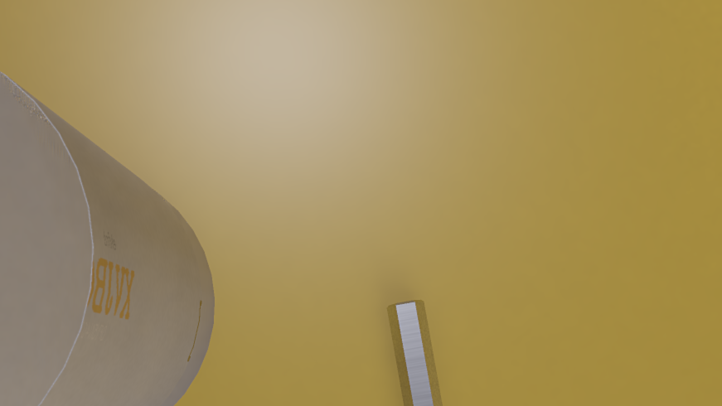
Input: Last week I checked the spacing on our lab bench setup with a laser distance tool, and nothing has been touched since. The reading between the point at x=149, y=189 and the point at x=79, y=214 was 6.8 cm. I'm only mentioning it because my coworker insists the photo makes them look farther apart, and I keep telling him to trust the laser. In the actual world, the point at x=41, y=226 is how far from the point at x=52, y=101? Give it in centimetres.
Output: 11.7
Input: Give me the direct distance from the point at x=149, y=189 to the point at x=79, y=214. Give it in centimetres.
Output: 6.8
